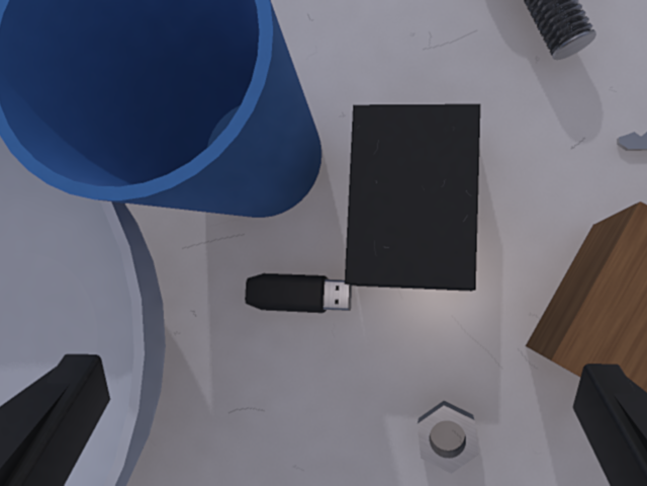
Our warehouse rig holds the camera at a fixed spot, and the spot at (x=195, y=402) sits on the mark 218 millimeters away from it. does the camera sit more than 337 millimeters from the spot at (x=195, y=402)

No

